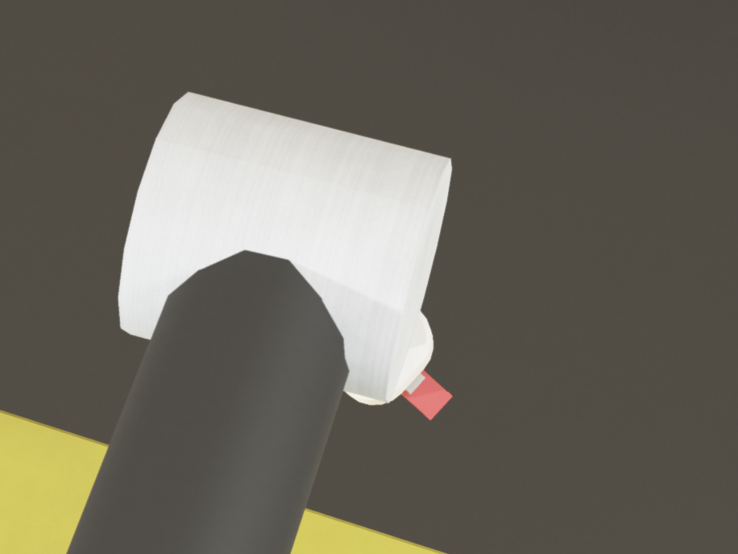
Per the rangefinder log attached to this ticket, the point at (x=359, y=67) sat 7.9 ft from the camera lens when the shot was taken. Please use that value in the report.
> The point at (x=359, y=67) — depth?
7.9 ft.
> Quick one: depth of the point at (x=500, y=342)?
7.5 ft.
